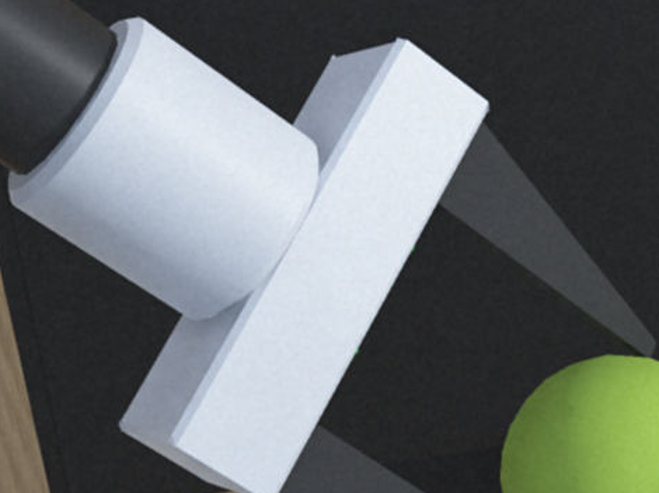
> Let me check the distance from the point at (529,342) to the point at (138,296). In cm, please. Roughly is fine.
Around 18 cm.
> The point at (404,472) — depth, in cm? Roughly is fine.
Around 90 cm.
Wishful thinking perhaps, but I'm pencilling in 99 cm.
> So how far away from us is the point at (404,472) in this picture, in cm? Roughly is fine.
Around 90 cm.
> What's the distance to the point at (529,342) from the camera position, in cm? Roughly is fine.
Around 72 cm.
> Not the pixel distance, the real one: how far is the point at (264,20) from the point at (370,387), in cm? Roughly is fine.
Around 21 cm.
